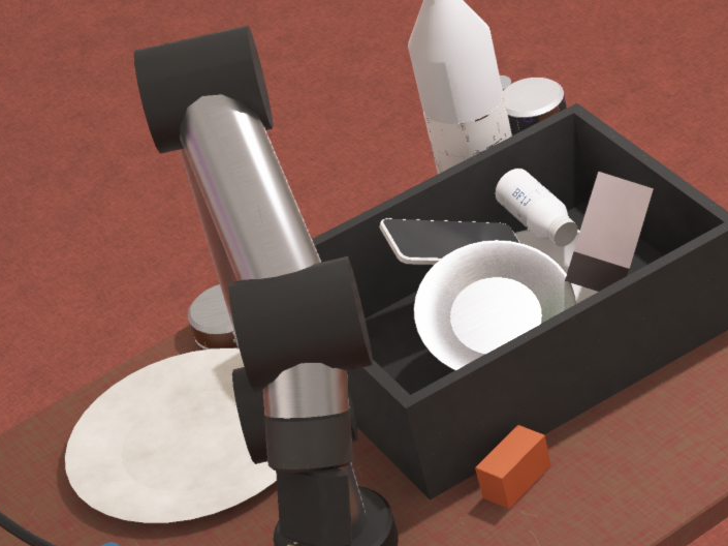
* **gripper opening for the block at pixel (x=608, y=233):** 0.06 metres
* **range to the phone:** 2.46 metres
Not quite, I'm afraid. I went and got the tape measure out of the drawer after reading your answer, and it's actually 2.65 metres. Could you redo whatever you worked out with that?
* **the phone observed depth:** 2.65 metres
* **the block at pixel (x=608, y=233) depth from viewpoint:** 2.55 metres
